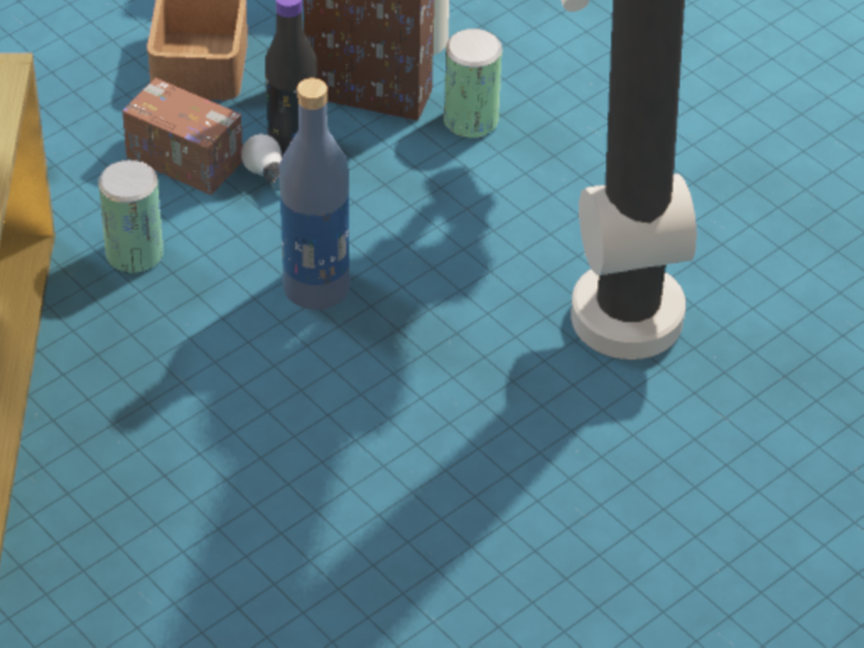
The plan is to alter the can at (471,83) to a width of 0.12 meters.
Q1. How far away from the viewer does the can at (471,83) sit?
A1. 2.97 meters

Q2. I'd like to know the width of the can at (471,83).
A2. 0.06 meters

